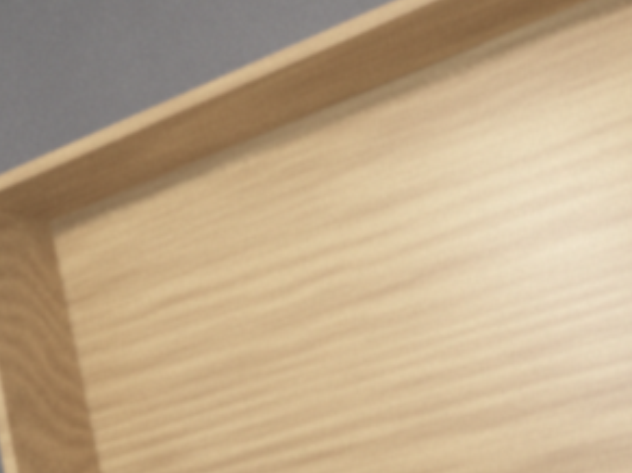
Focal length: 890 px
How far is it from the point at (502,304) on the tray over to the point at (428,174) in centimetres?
about 2.6 centimetres
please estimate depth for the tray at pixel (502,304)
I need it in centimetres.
about 14.5 centimetres
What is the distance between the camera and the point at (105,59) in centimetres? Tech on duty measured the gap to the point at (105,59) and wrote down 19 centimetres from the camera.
19 centimetres
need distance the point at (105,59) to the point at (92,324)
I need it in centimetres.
about 5.6 centimetres
